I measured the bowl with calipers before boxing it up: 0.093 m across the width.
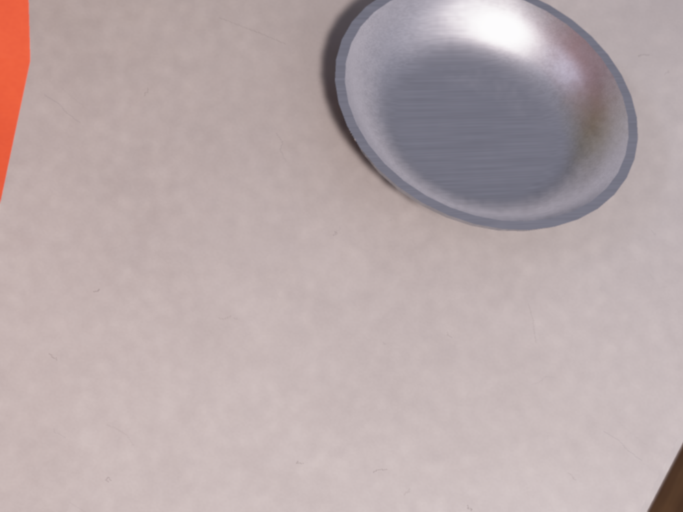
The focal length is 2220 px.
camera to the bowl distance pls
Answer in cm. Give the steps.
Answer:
True size ≈ 9.3 cm, as given
Endpoints: (345, 35), (626, 175)
Size in pixels = √((626 − 345)² + (175 − 35)²) = 314 px
Depth = focal length × true size / size in pixels = 2220 × 9.3 / 314 = 65.8 cm
